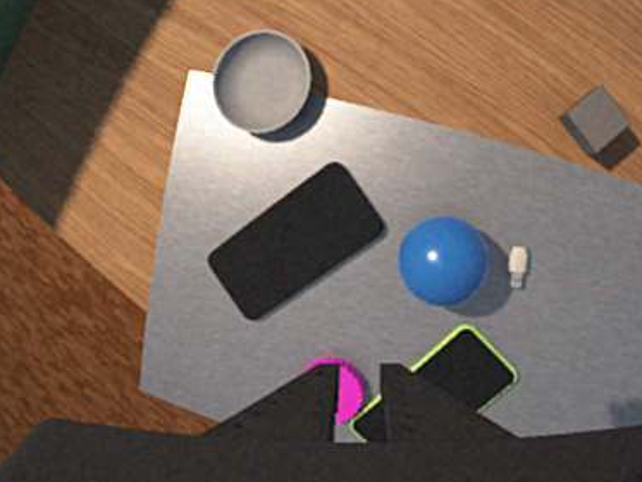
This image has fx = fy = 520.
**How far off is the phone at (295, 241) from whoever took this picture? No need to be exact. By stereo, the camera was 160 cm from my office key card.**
Along the camera's viewing axis, the phone at (295, 241) is 42 cm out.

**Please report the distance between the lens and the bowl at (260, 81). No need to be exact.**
In camera coordinates, the bowl at (260, 81) has a depth of 41 cm.

